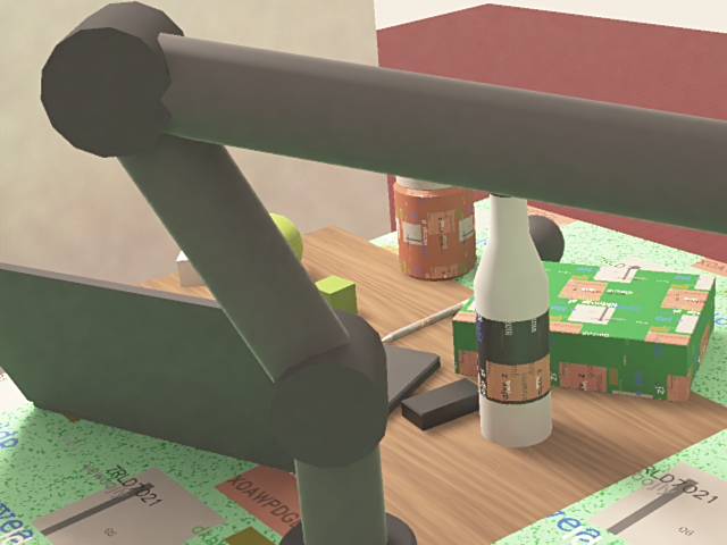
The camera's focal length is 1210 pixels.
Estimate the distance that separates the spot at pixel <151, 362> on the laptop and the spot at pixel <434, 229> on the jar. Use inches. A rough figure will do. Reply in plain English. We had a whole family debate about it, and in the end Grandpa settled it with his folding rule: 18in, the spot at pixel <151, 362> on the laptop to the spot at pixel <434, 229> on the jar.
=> I get 18in.
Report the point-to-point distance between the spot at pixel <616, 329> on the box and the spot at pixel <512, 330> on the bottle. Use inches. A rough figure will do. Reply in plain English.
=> 6in
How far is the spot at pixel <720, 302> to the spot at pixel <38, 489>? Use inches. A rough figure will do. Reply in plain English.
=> It comes to 28in.
